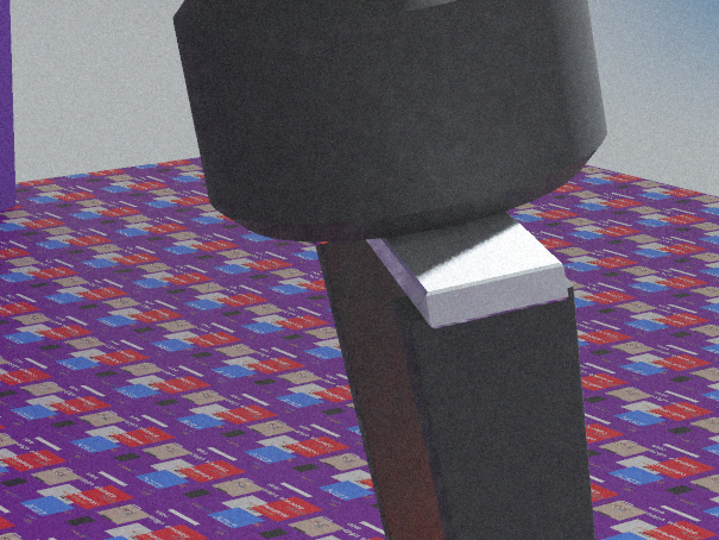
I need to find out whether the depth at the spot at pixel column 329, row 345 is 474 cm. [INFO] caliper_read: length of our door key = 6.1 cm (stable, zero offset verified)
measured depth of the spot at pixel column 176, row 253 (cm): 525.4
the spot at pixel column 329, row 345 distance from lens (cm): 453.2
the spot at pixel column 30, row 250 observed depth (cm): 527.6
